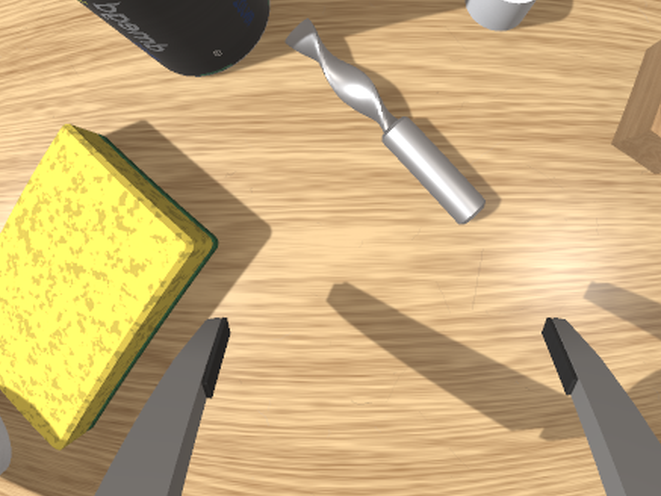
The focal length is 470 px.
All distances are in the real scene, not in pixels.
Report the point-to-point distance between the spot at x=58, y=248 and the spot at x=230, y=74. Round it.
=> Roughly 9cm.
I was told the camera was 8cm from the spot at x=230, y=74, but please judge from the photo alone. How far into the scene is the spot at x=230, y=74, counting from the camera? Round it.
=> Close to 17cm.
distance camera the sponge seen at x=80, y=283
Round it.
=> It's roughly 15cm from the lens.
